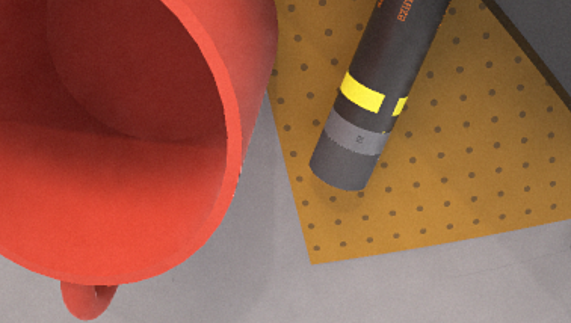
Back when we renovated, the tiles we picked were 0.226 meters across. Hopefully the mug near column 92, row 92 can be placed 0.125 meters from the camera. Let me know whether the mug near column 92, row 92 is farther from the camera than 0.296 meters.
no
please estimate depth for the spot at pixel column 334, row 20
It's 0.199 meters away.
